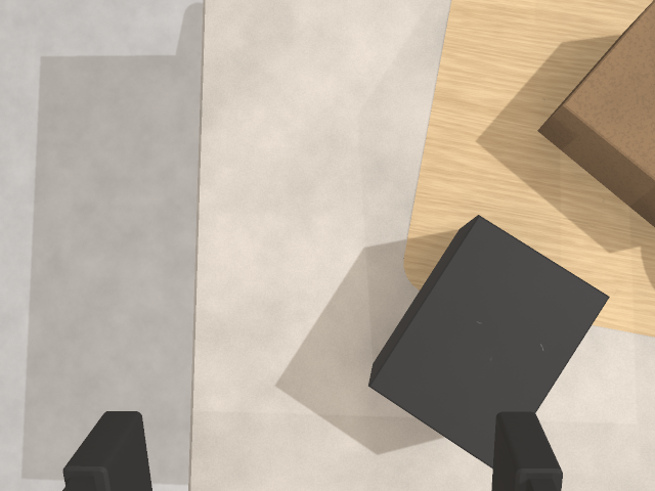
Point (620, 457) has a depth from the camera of 0.32 metres.
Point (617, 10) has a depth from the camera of 0.34 metres.
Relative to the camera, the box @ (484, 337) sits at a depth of 0.26 metres.
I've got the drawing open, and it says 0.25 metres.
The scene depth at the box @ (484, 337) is 0.25 metres.
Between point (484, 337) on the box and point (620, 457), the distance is 0.13 metres.
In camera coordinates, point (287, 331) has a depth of 0.33 metres.
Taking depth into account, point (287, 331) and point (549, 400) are 0.14 metres apart.
